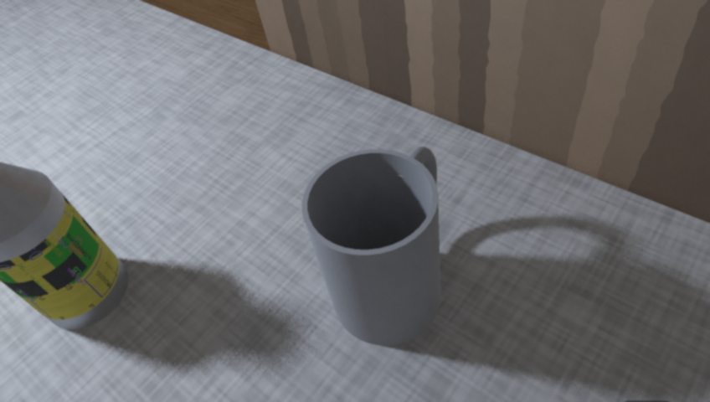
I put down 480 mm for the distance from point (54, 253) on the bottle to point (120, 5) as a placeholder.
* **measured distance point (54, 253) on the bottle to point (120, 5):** 468 mm
